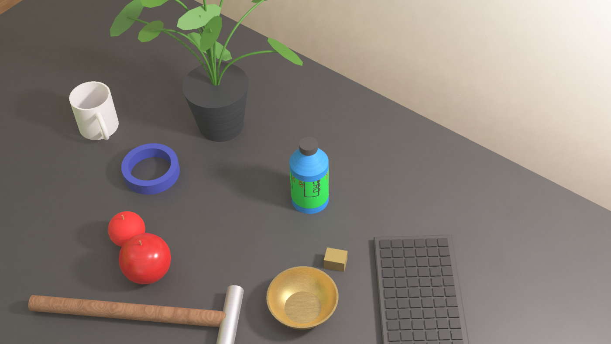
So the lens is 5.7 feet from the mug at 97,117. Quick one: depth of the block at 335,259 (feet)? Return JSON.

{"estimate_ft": 5.1}

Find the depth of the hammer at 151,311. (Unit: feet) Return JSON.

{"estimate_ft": 4.9}

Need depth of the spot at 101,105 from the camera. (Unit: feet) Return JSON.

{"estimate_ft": 5.7}

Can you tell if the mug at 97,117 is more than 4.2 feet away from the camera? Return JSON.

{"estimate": true}

